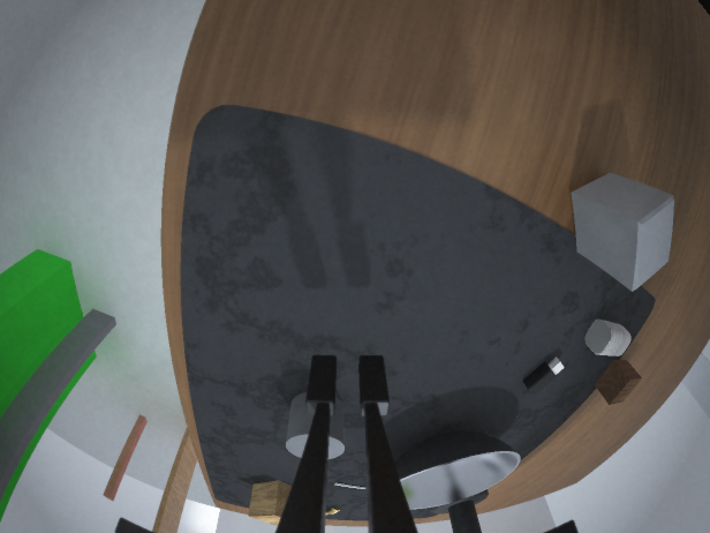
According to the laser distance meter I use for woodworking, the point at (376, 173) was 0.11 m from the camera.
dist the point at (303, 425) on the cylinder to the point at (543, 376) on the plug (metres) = 0.17
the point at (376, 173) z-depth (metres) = 0.11
